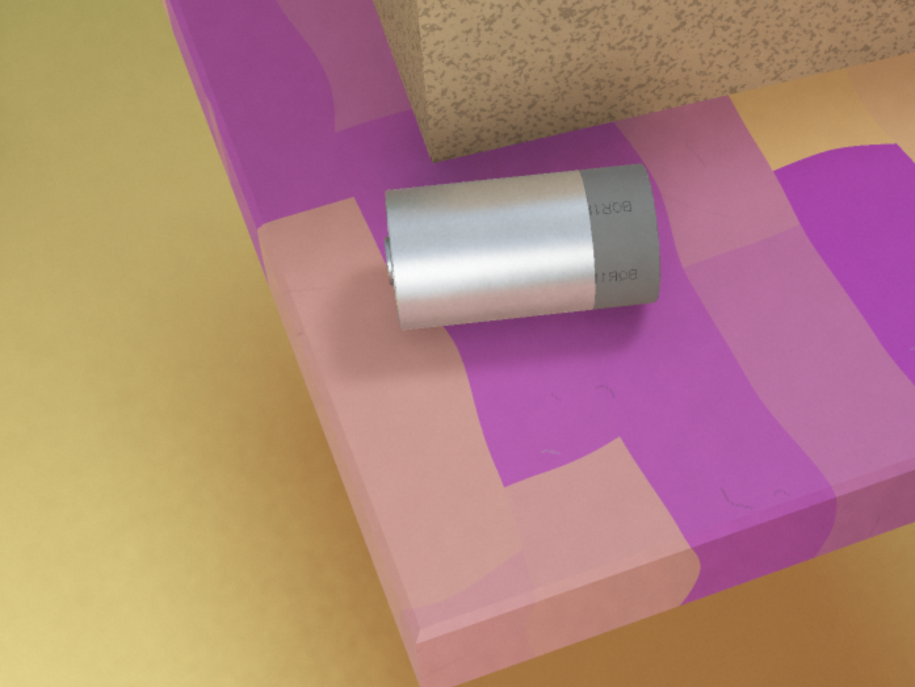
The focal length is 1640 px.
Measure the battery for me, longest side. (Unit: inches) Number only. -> 2.4
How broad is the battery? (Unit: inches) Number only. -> 1.3
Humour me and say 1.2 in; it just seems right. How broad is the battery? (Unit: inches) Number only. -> 1.3
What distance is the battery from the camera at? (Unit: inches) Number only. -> 14.6
